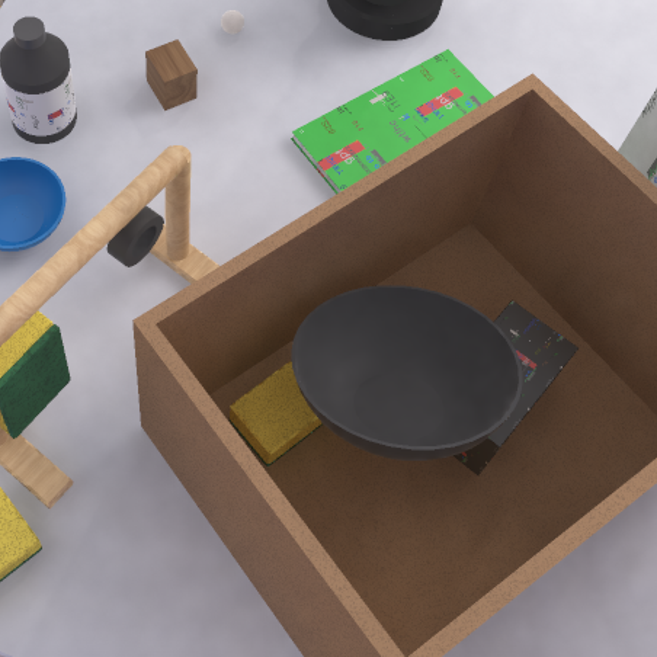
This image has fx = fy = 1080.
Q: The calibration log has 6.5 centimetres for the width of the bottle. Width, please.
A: 6.5 centimetres.
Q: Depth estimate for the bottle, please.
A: Roughly 104.2 centimetres.
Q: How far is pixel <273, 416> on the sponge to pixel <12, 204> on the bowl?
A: Roughly 34.5 centimetres.
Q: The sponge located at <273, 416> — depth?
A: Roughly 93.4 centimetres.
